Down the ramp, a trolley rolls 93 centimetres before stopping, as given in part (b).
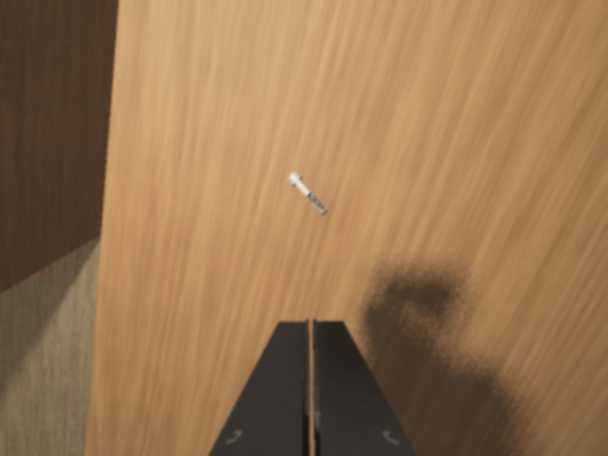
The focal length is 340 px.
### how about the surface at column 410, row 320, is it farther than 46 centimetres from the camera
No

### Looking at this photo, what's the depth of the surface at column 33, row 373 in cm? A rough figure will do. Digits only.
117

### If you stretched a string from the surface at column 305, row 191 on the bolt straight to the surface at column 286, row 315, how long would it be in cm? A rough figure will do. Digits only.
12

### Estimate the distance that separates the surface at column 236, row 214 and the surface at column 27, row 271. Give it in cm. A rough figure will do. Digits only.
71

